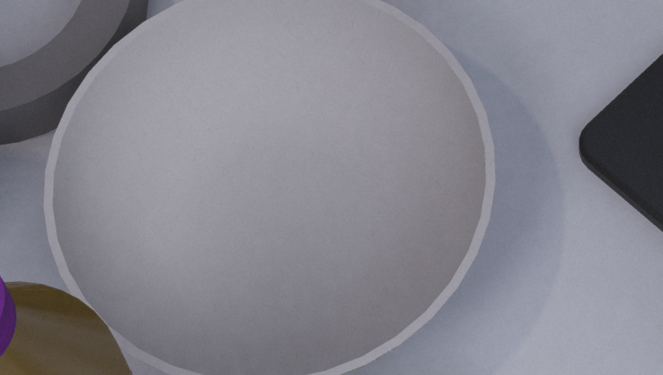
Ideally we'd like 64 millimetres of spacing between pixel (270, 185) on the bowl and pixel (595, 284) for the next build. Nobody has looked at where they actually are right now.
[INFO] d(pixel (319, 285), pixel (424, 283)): 39 millimetres
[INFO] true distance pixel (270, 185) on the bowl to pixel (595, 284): 115 millimetres
